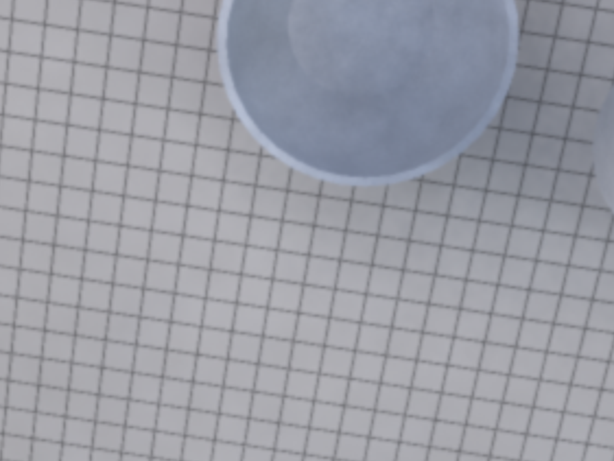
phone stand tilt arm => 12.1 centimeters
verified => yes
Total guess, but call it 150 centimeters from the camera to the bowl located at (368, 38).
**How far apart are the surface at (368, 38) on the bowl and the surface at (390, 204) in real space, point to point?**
6.3 centimeters

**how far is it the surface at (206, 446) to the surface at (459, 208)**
13.7 centimeters

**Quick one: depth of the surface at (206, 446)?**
44 centimeters

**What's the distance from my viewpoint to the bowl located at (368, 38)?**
37.8 centimeters

